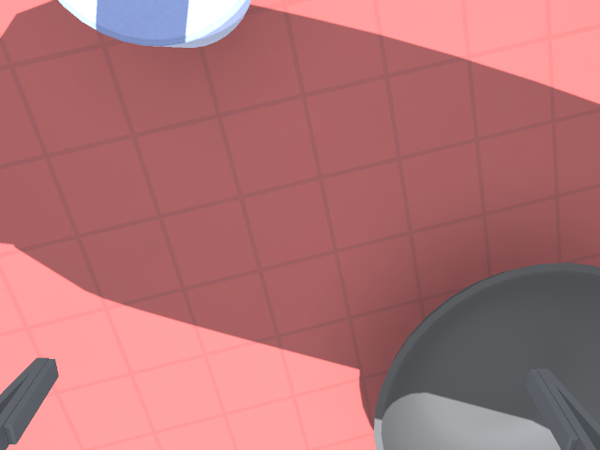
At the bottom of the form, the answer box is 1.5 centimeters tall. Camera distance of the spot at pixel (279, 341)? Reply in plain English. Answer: About 22.1 centimeters.
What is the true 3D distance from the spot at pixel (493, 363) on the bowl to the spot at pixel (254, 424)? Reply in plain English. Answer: roughly 11.1 centimeters
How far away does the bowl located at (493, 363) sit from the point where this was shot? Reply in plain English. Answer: 23.3 centimeters, roughly.
